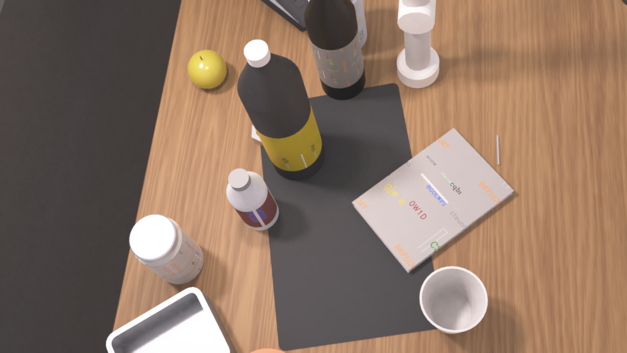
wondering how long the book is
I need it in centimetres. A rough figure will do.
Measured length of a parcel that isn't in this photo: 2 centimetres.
20 centimetres
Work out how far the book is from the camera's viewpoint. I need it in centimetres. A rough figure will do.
103 centimetres
